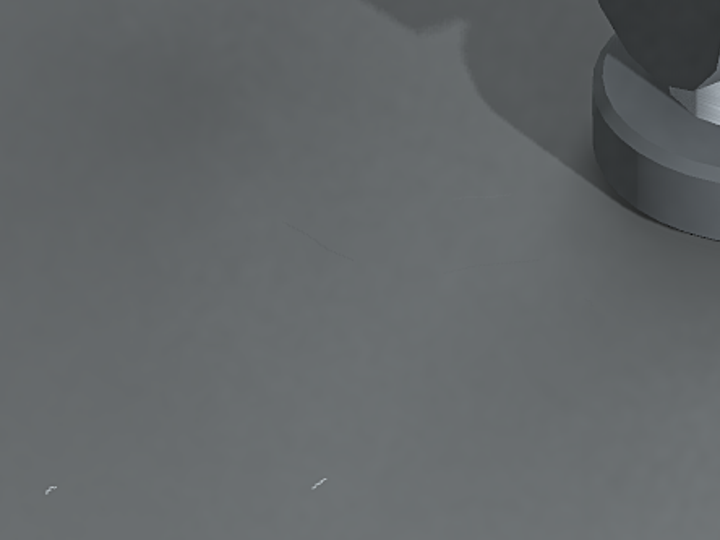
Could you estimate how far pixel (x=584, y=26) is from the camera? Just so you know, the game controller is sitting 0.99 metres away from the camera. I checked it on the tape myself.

Approximately 1.311 metres

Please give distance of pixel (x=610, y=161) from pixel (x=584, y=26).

Approximately 0.114 metres

